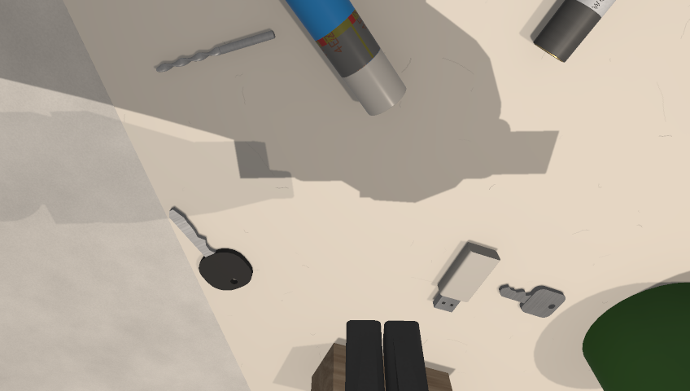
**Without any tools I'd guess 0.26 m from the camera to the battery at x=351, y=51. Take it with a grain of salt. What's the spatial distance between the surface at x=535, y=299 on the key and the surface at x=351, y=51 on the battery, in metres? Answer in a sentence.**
The Euclidean distance from the surface at x=535, y=299 on the key to the surface at x=351, y=51 on the battery measures 0.182 m.

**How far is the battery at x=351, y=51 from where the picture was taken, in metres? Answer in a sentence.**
Relative to the camera, the battery at x=351, y=51 sits at a depth of 0.144 m.

